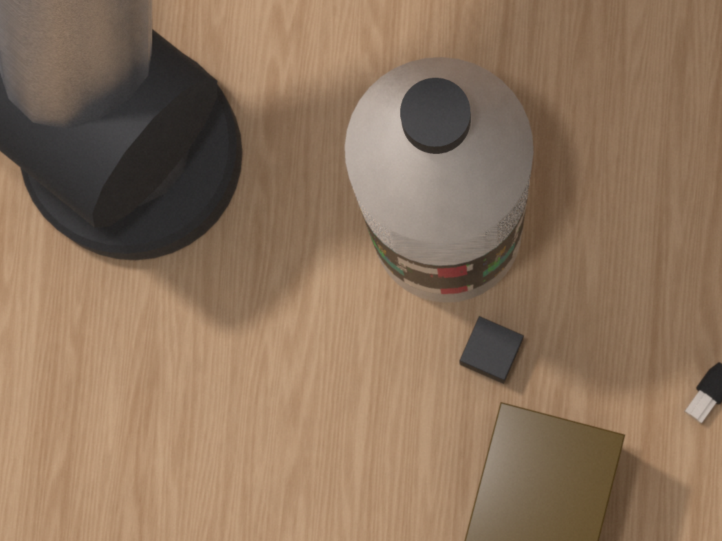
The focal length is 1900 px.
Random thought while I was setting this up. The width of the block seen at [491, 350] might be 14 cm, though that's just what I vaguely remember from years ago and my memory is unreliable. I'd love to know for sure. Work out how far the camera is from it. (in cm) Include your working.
Physical size ≈ 2.8 cm
Opposite edges: (468, 339), (513, 359)
Size in the image = √((513 - 468)² + (359 - 339)²) = 49 px
Distance = focal length · physical size / size in the image = 1900 · 2.8 / 49 = 108.6 cm
